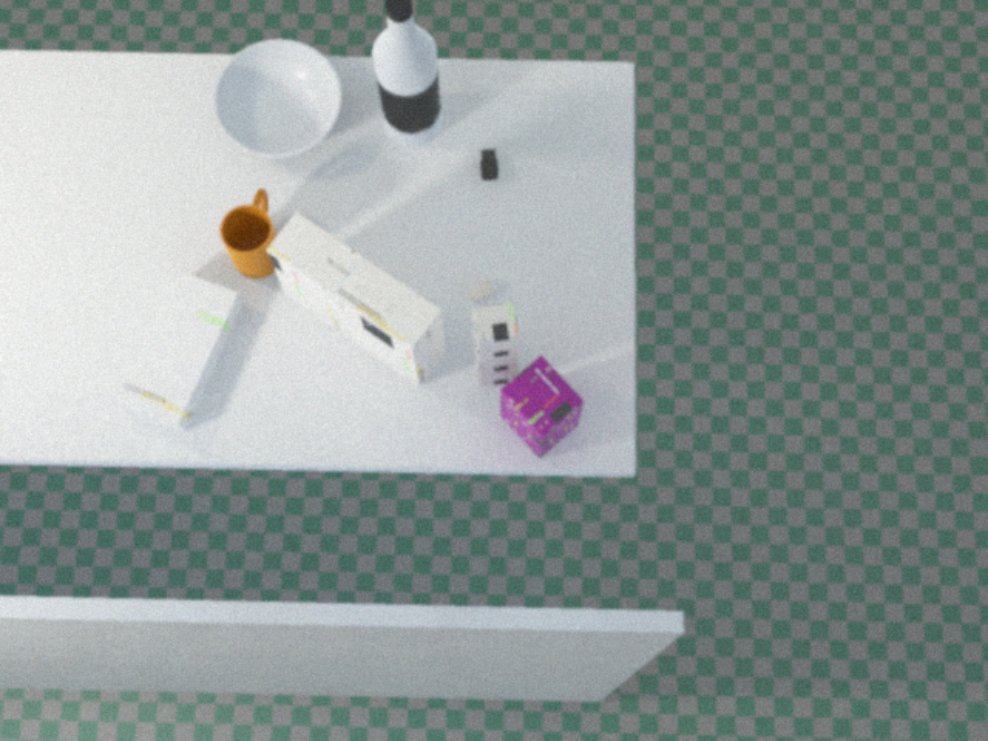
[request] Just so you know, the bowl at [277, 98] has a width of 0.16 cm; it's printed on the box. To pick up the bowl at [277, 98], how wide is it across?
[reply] That 0.16 cm doesn't fit this picture. I'd estimate 0.16 m.
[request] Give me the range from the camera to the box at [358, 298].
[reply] 1.71 m.
